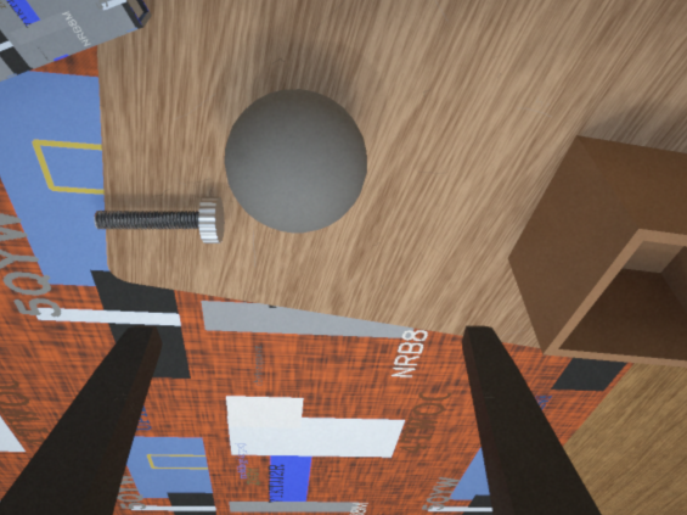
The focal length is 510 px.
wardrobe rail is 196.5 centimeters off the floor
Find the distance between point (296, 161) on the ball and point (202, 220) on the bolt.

8.4 centimeters

